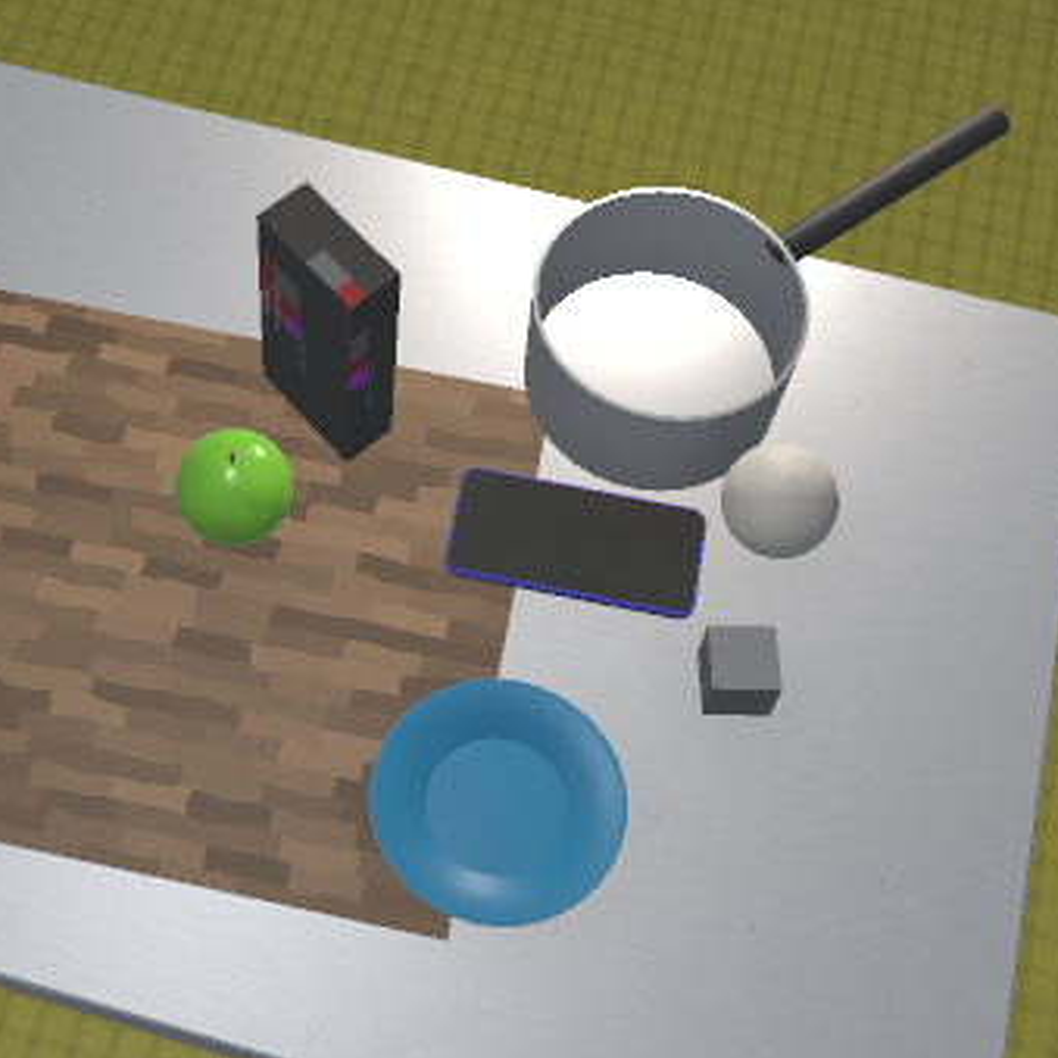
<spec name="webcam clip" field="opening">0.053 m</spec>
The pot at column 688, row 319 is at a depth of 1.4 m.
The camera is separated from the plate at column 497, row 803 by 1.3 m.
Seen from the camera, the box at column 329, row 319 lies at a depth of 1.3 m.
